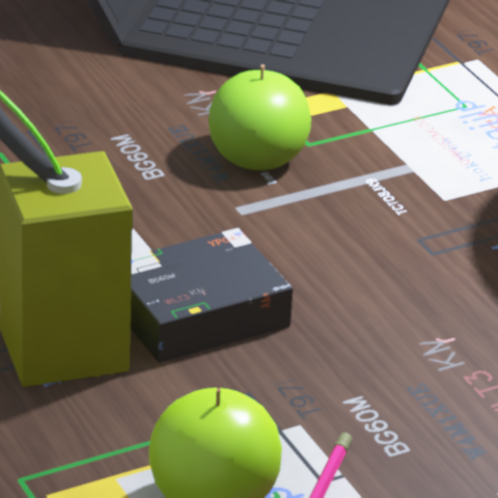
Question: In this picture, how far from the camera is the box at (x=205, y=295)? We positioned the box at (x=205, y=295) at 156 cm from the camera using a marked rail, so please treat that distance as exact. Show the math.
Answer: Distance from the camera ~ 156.0 cm (from the question)
So the depth is 156.0 cm.
